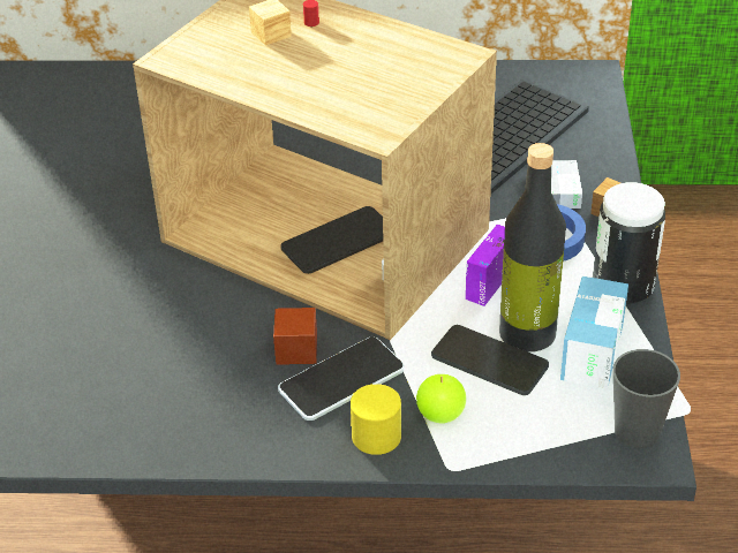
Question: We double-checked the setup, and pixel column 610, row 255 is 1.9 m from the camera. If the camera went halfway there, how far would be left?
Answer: It works out to 0.95 m.

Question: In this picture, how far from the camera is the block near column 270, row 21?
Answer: 1.88 m from the camera.

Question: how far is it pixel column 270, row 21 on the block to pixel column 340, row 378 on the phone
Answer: 0.49 m

